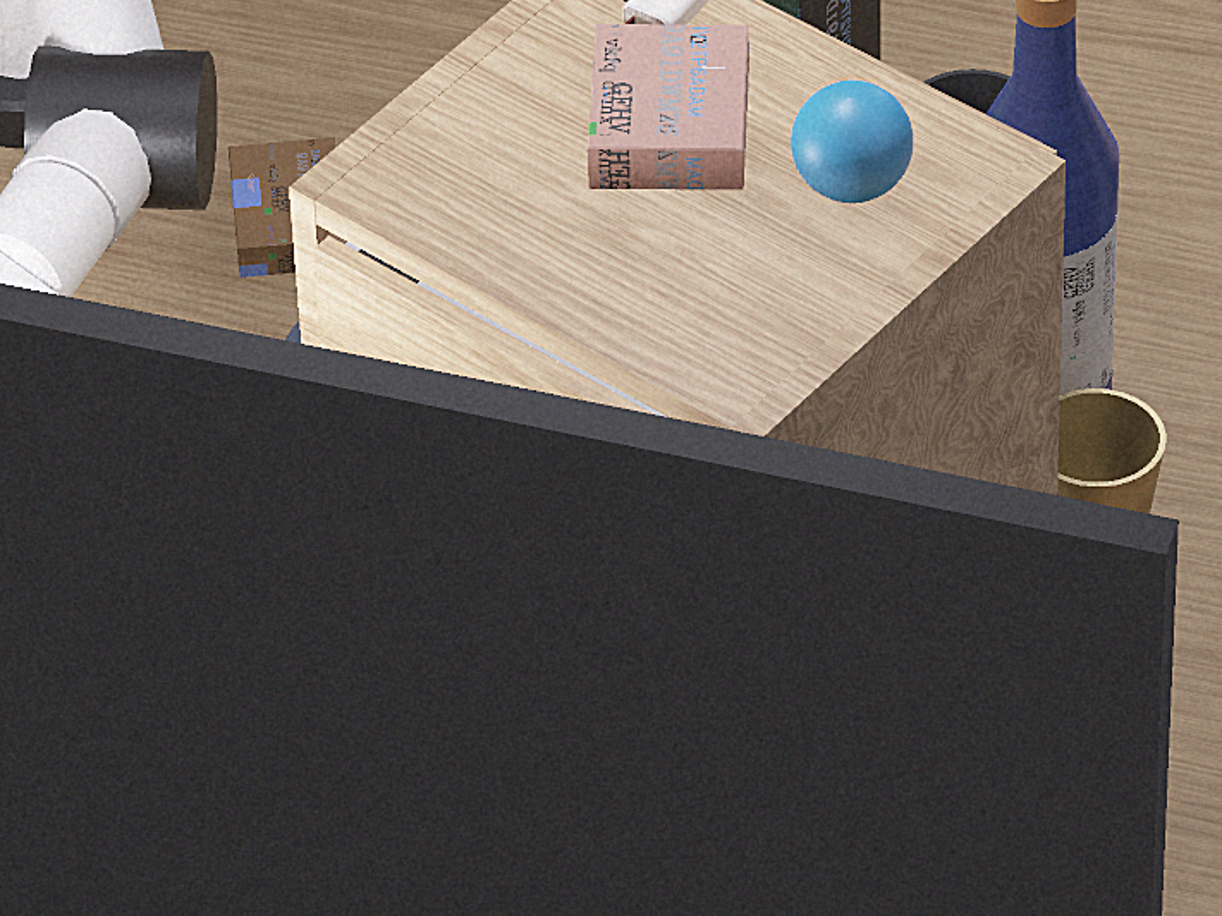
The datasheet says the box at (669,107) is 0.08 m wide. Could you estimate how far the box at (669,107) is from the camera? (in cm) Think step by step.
True size = 8.0 cm (given)
Edge pixels: (590, 105), (747, 107)
Size in the image = sqrt((747 - 590)**2 + (107 - 105)**2) = 157 px
Focal length ~ 7170 px
Depth = focal length * true size / size in the image = 7170 * 8.0 / 157 = 365.4 cm
